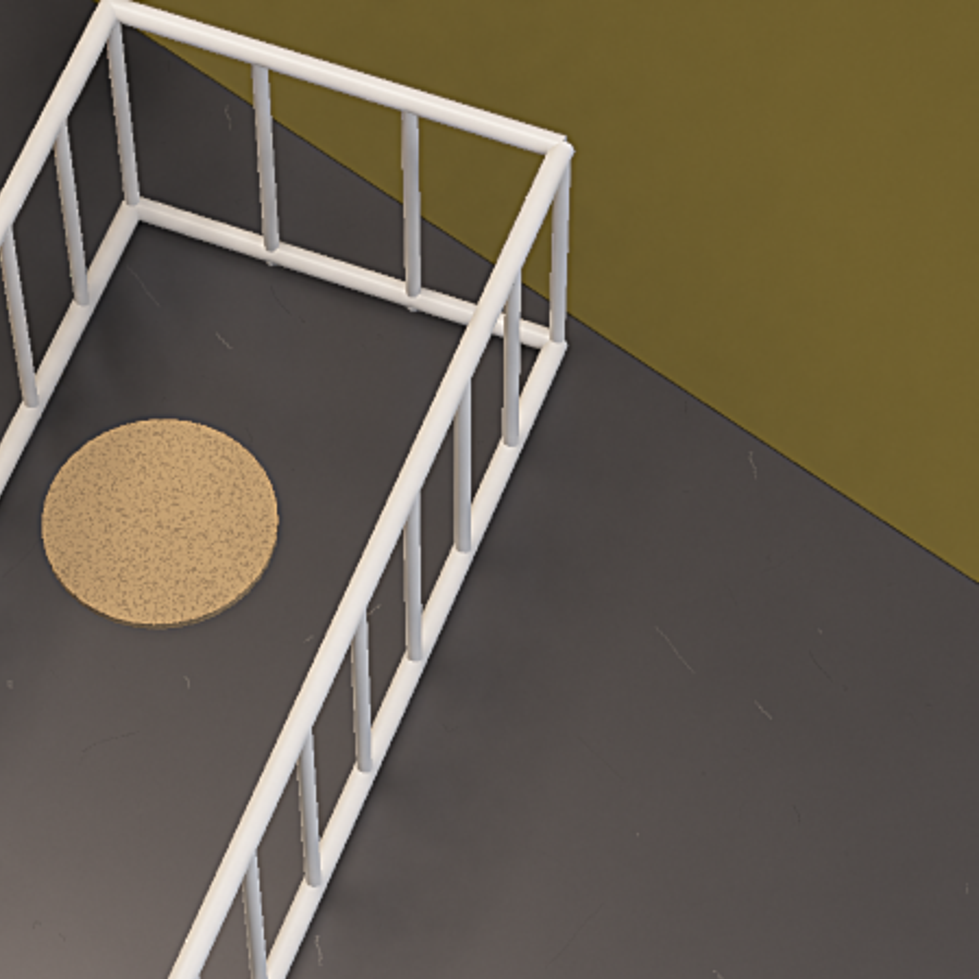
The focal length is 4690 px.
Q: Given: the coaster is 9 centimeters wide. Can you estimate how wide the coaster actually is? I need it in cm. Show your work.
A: Real span ≈ 9.0 cm (your figure)
No estimate is needed, so the answer is 9.0 cm.
